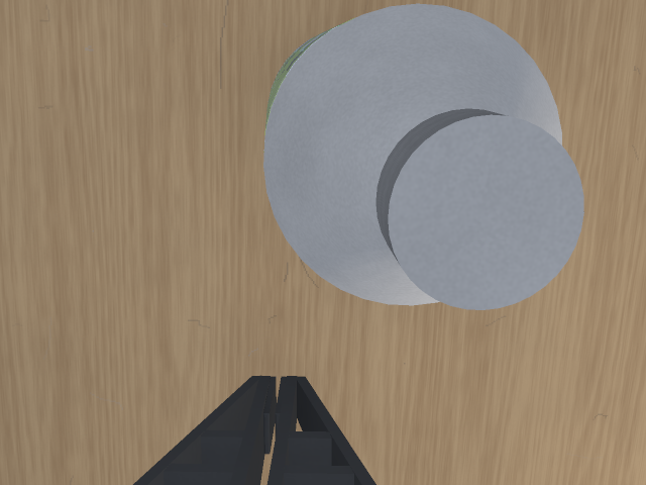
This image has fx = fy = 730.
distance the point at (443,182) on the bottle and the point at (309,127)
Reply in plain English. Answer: It's about 1.8 inches.
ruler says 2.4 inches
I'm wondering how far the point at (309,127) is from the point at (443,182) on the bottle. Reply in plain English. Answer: Using the given value, 2.4 inches.
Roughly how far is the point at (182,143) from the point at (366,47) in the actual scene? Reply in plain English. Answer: It comes to 8 inches.
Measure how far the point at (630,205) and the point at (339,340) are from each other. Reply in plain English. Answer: 7 inches
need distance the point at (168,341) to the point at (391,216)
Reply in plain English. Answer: I get 11.3 inches.
